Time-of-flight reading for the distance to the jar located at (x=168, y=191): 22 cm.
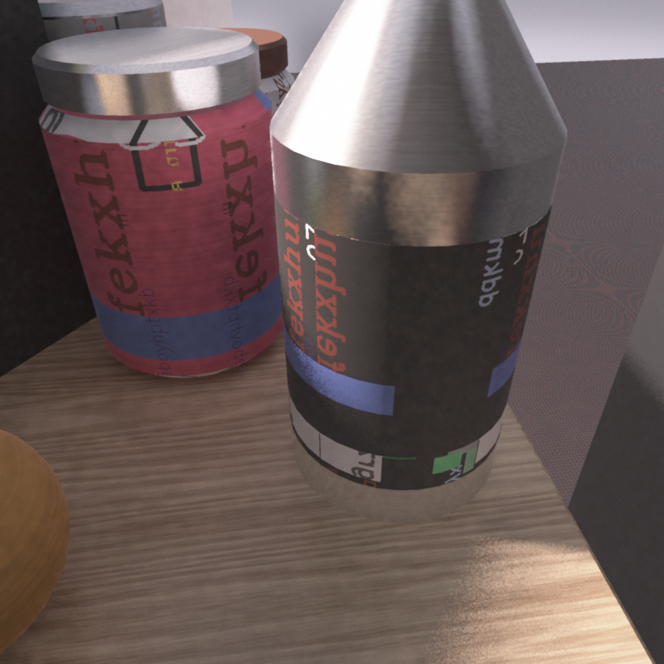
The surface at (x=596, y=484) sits 90.5 cm from the camera.
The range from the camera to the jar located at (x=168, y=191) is 22 cm.
